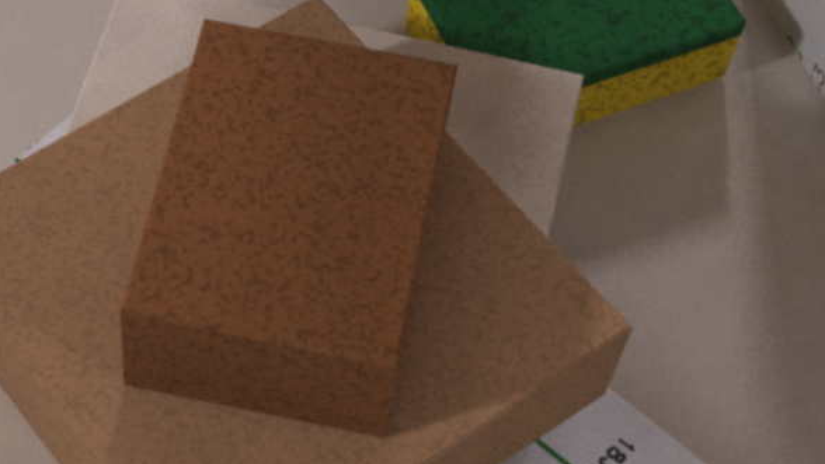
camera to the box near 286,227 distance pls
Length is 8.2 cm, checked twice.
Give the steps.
Physical span = 8.2 cm, as given
Endpoints: (245, 408), (319, 40)
Span in the image = sqrt((319 - 245)**2 + (408 - 40)**2) = 375 px
Focal length ~ 1860 px
Depth = focal length * physical span / span in the image = 1860 * 8.2 / 375 = 40.7 cm
